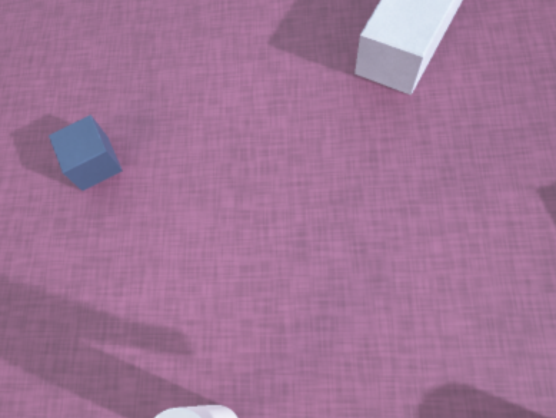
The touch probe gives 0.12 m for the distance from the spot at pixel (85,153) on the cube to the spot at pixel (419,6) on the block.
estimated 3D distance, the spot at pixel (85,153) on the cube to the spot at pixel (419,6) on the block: 0.12 m.
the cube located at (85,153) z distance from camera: 0.163 m.
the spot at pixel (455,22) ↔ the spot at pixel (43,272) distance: 0.174 m.
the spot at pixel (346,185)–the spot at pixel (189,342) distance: 0.074 m.
